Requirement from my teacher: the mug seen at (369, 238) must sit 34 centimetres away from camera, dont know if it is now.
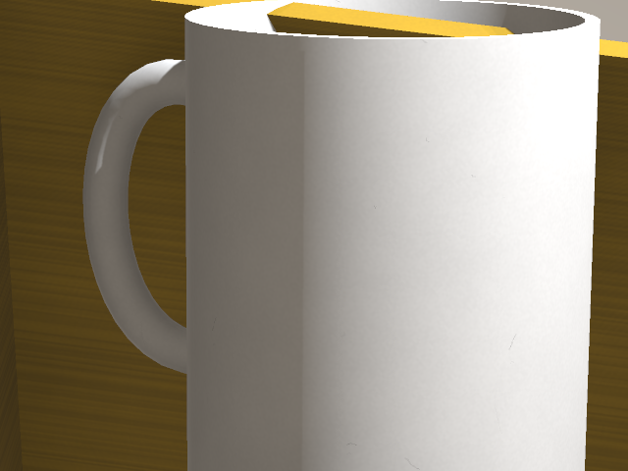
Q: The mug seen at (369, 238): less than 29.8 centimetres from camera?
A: No.
